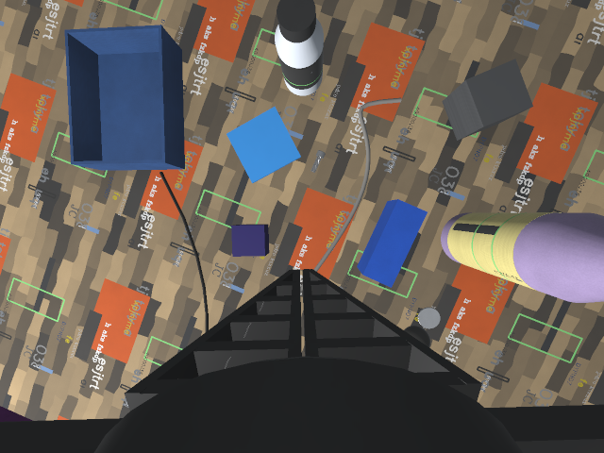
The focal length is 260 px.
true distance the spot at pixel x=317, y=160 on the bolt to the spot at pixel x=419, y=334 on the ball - 215 millimeters
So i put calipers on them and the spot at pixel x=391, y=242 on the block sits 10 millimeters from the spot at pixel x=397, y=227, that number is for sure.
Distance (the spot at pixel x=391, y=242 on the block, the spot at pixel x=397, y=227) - 10 millimeters
